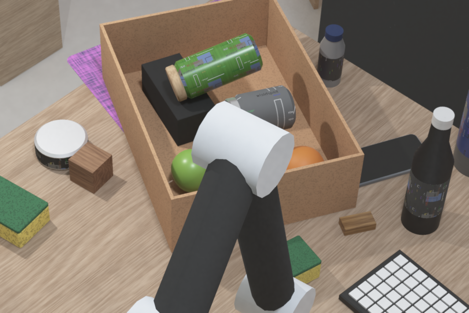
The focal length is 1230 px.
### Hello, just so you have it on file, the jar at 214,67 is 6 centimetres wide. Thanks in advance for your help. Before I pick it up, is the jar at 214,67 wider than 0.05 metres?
yep

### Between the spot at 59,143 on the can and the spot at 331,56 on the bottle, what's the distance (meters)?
approx. 0.45 metres

